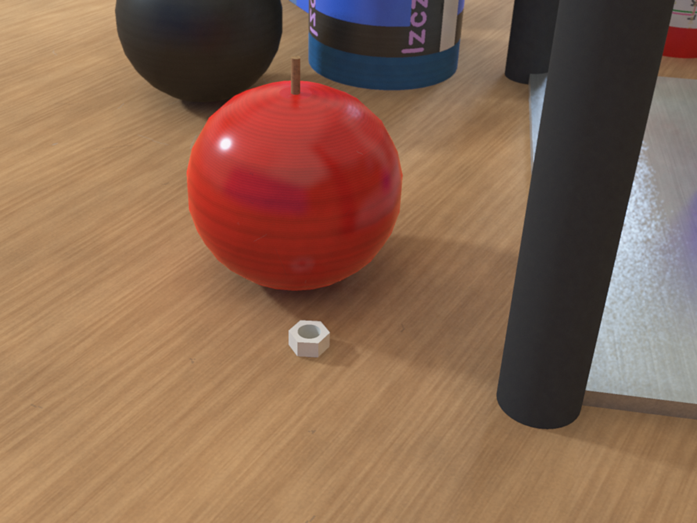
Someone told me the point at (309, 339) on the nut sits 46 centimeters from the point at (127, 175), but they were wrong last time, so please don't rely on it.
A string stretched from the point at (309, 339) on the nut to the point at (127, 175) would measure 12 centimeters.
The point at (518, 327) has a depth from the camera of 21.8 centimeters.
